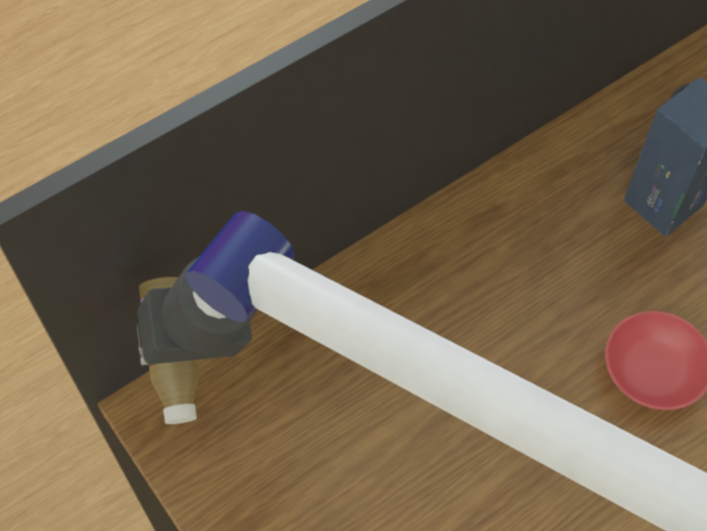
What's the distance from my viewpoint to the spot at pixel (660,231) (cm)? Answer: Estimated at 141 centimetres.
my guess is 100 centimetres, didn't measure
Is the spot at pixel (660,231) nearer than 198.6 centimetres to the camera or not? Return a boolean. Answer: True
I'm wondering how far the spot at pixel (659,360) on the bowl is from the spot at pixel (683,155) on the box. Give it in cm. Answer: Roughly 23.7 centimetres in a straight line.
